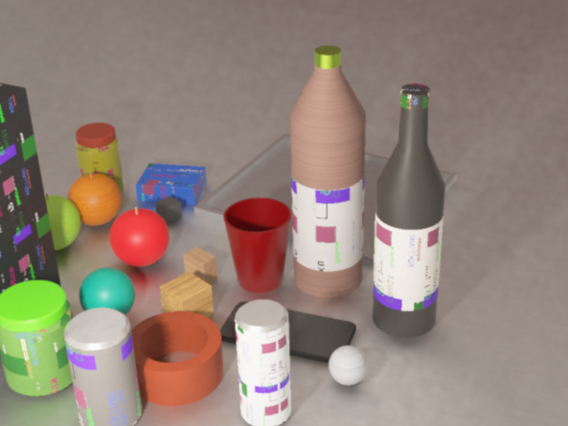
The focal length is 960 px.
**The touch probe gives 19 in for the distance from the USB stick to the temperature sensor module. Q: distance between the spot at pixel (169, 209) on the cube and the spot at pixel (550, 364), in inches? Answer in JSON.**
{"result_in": 22}

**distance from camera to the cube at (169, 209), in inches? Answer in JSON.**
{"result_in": 53.1}

